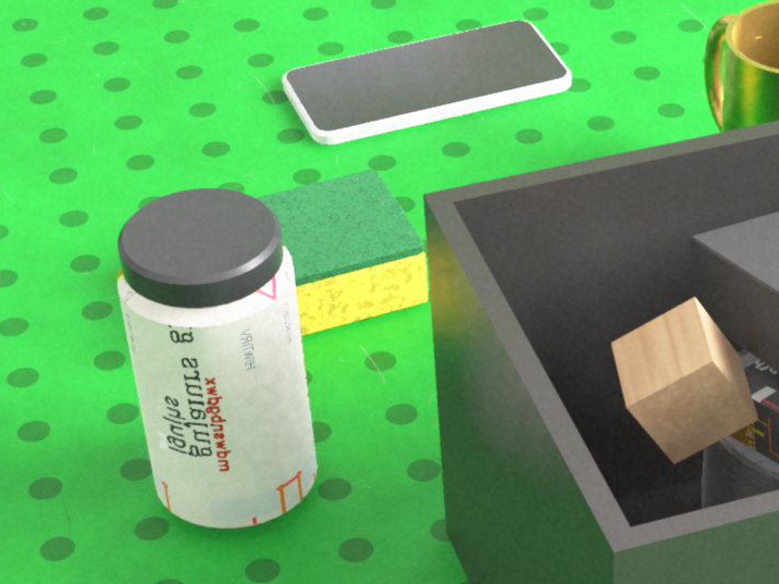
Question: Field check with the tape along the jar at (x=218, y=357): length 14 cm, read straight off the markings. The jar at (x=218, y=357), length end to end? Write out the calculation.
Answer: Actual size ≈ 14.0 cm (as stated)
Answer: 14.0 cm
